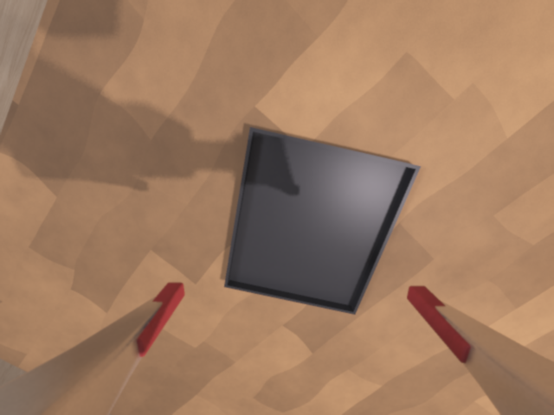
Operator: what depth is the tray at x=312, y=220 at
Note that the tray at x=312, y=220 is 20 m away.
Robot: Roughly 20.5 cm. The 20 m figure must have the wrong number or unit.
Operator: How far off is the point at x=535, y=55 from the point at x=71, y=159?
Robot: 39.9 cm.
